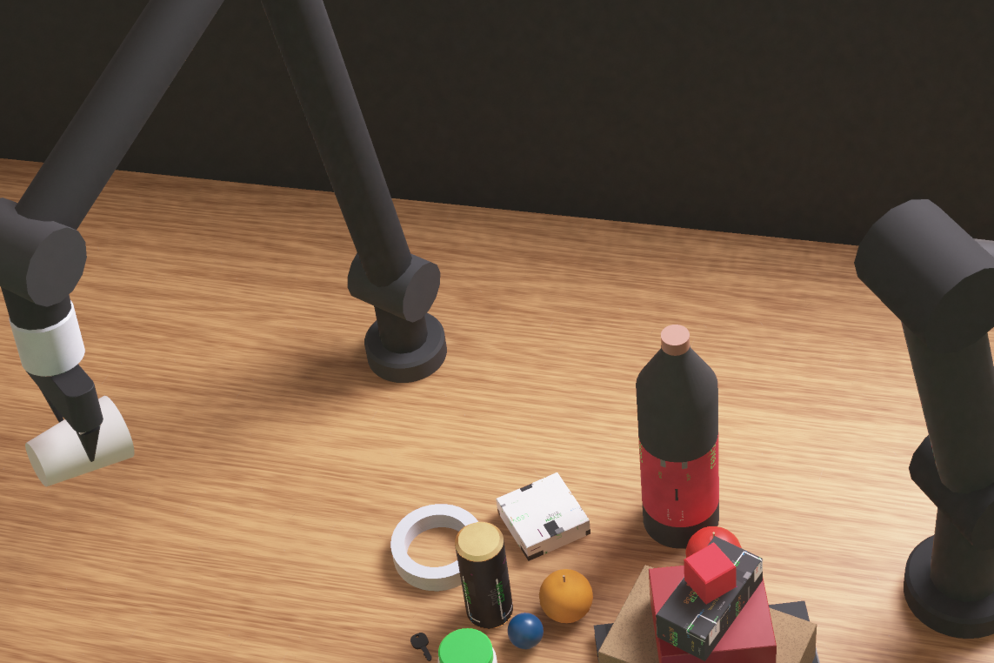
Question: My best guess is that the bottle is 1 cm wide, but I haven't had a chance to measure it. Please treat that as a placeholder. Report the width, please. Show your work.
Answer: Depth ≈ 209.4 cm
Opposite edges: (638, 437), (717, 436)
Span in the image = sqrt((717 - 638)^2 + (437 - 436)^2) = 79 px
Focal length ≈ 1930 px
True span = depth * span in the image / focal length = 209.4 * 79 / 1930 = 8.6 cm
